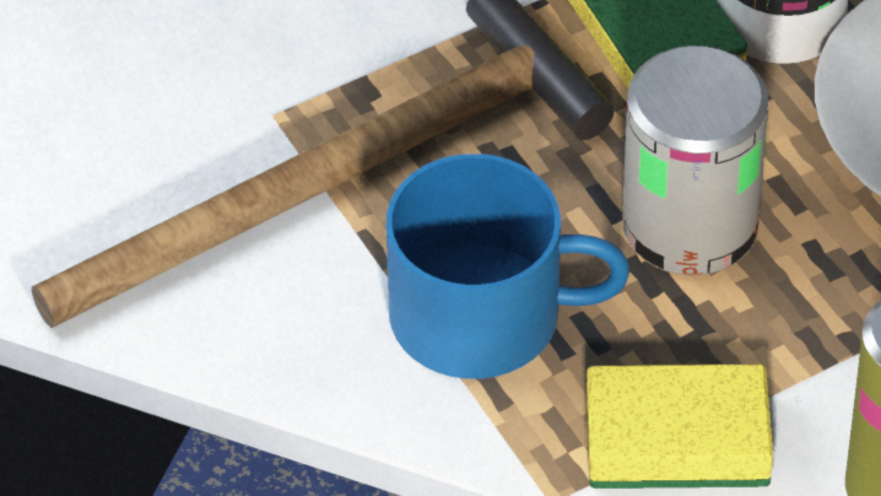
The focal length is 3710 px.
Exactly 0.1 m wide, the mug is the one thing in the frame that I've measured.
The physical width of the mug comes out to 0.1 m.
